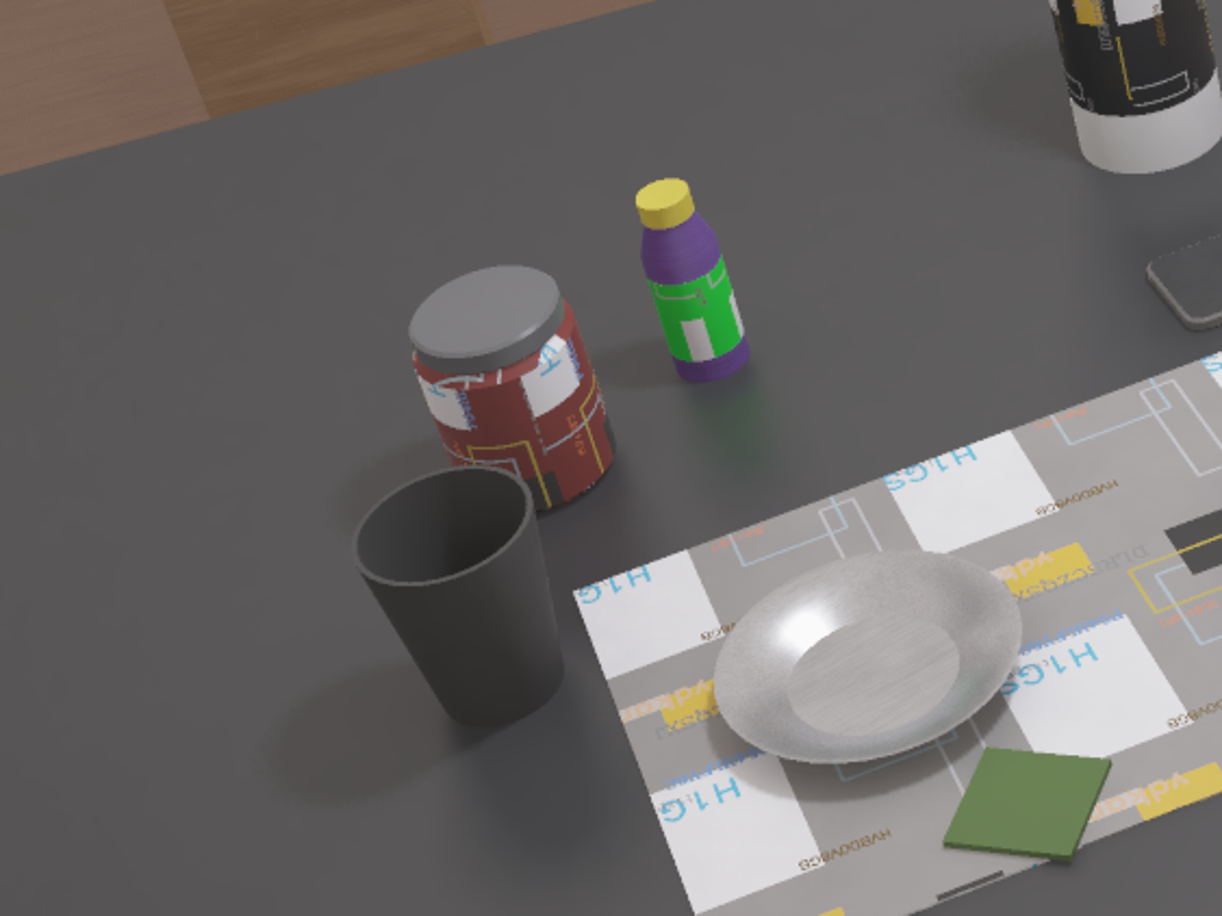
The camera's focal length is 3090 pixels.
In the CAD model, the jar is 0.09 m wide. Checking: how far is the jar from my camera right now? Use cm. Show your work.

Real size ≈ 9.0 cm (from the question)
Edge pixels: (436, 419), (590, 360)
Size in the image = sqrt((590 - 436)^2 + (419 - 360)^2) = 165 px
Depth = focal length * real size / size in the image = 3090 * 9.0 / 165 = 168.5 cm
